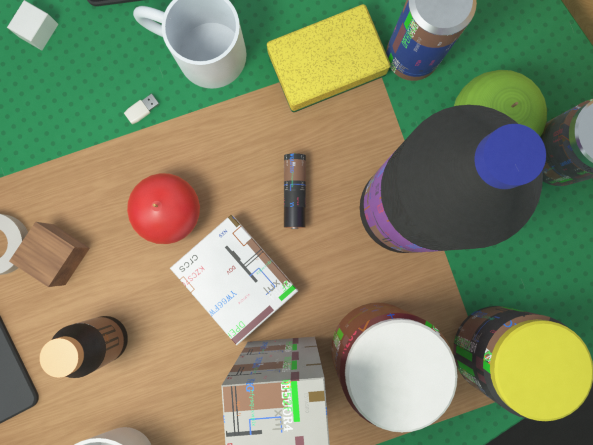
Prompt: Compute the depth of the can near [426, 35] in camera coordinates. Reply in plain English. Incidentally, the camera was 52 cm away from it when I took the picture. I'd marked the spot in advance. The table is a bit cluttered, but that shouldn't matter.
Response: 52 cm from the camera.

